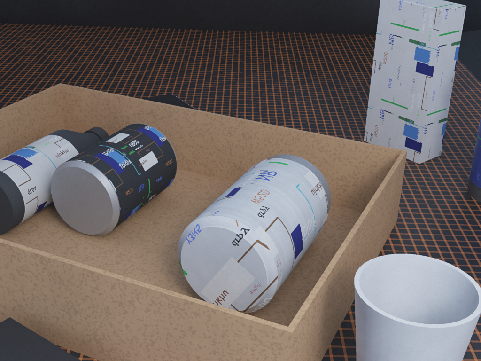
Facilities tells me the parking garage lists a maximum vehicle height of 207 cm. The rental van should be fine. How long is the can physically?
~13 cm.
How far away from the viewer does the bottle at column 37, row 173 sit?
~64 cm.
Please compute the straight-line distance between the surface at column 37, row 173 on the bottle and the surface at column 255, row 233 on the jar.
~25 cm.
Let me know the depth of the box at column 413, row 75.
~78 cm.
